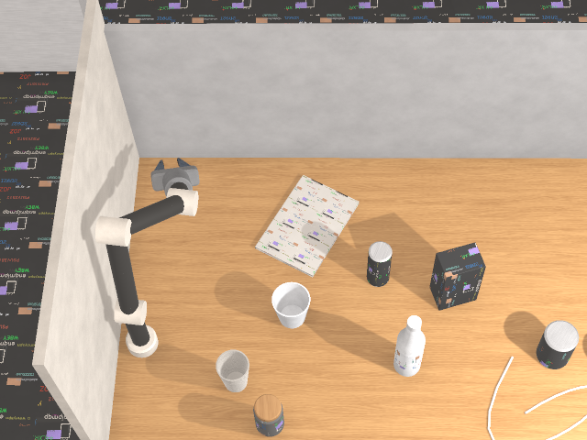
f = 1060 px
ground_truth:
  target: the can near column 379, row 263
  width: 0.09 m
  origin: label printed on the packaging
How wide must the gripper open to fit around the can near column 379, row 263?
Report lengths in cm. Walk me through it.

True size ≈ 9.0 cm, as given
There's nothing to calculate: the width is 9.0 cm.
